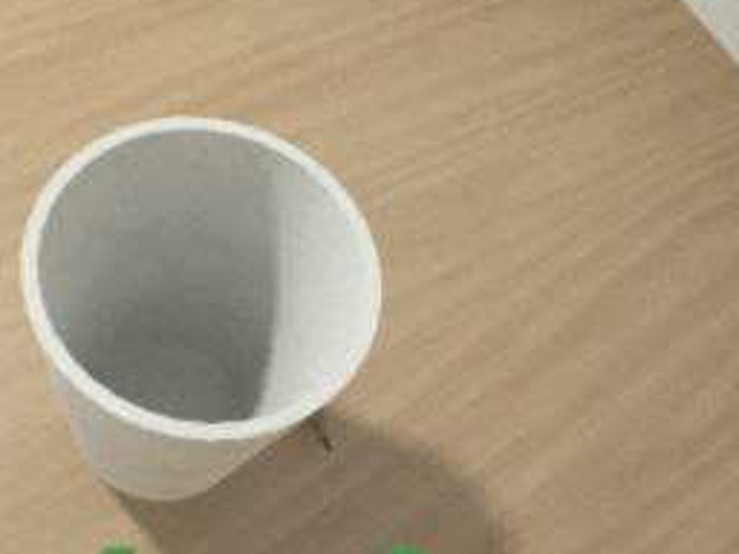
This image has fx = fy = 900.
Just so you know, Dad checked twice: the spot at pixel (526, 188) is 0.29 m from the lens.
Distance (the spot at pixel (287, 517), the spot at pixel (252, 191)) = 0.085 m
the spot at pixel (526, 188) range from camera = 0.29 m
